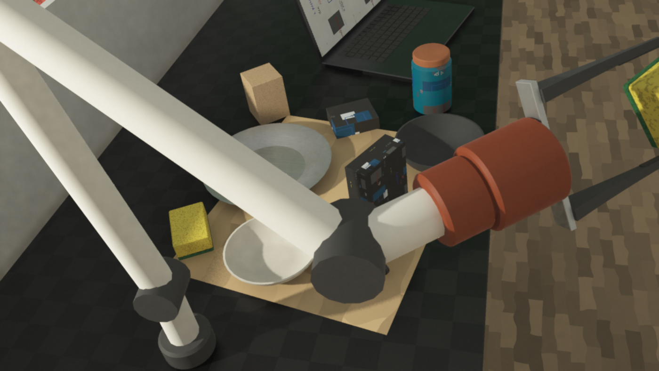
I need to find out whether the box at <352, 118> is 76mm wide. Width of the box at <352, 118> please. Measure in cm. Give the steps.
Distance from the camera ≈ 114.5 cm
Opposite edges: (330, 124), (375, 112)
Apparent size = √((375 - 330)² + (124 - 112)²) = 47 px
Focal length ≈ 610 px
Physical size = distance from the camera × apparent size / focal length = 114.5 × 47 / 610 = 8.8 cm
